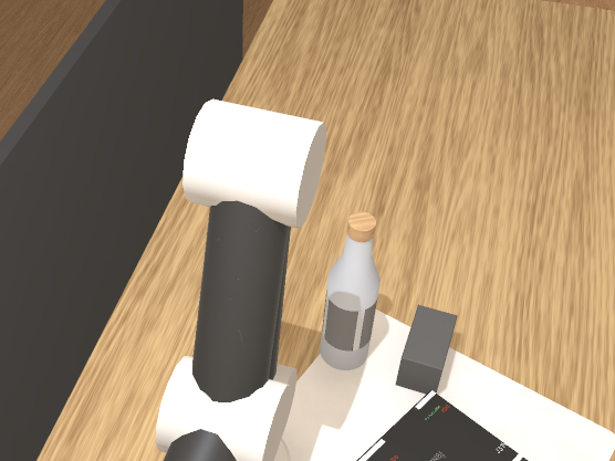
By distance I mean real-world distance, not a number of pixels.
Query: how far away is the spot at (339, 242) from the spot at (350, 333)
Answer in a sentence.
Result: I'd say 23.6 centimeters.
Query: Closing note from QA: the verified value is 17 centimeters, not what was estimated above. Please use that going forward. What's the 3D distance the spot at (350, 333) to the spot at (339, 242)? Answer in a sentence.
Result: The stated value is 17 centimeters.
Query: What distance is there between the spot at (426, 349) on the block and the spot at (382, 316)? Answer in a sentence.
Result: I get 8.5 centimeters.
